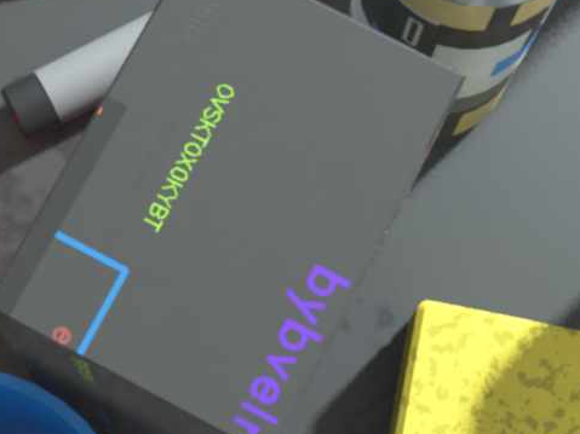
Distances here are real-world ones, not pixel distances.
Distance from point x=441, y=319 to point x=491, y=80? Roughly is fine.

0.07m

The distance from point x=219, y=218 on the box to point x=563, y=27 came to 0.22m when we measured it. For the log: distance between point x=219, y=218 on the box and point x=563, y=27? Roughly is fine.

0.22m

